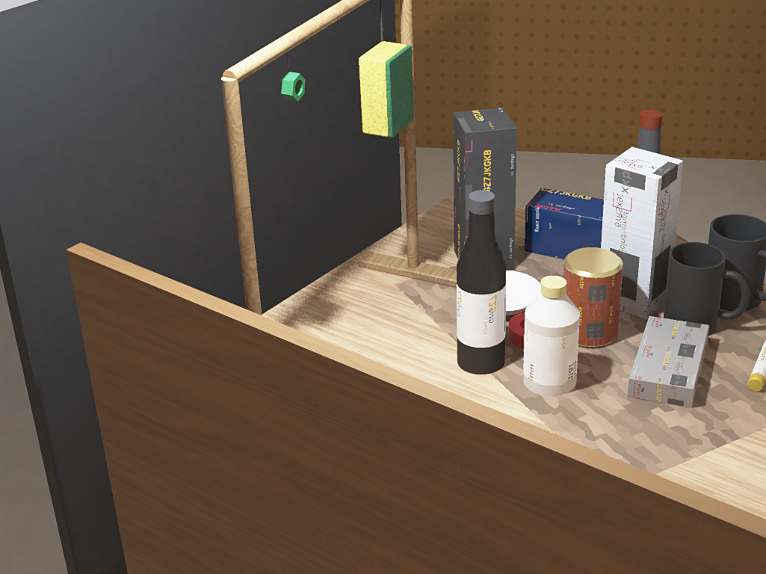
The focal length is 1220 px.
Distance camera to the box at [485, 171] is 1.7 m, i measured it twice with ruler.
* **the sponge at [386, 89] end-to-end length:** 0.12 m
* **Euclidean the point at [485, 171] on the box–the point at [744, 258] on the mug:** 0.37 m
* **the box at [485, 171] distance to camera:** 1.7 m
